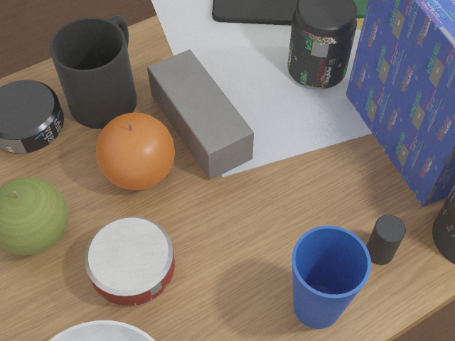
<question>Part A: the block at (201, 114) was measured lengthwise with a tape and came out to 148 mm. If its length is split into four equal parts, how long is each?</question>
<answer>37 mm</answer>
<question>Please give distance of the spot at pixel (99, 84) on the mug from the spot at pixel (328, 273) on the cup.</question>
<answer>308 mm</answer>
